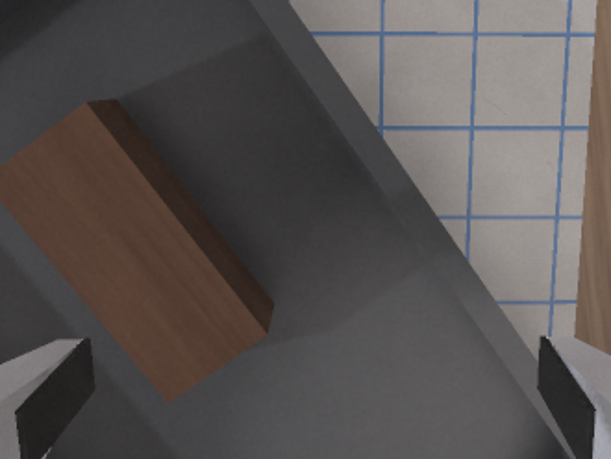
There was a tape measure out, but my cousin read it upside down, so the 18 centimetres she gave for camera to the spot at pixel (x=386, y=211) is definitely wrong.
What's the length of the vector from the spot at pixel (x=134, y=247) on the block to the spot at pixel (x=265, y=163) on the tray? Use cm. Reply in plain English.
The spot at pixel (x=134, y=247) on the block and the spot at pixel (x=265, y=163) on the tray are 4.8 centimetres apart.
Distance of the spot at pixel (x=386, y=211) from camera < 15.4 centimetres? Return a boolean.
False
